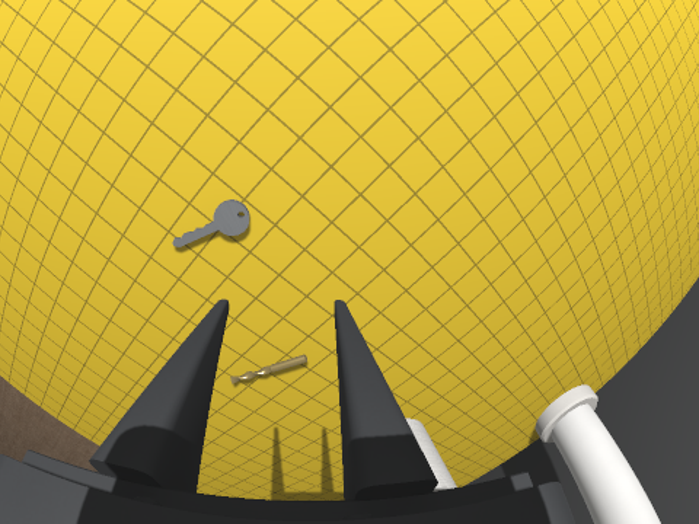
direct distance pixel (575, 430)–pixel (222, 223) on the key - 42 cm
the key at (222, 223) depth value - 19 cm
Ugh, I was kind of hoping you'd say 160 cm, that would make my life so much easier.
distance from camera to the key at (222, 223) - 19 cm
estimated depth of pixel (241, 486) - 34 cm
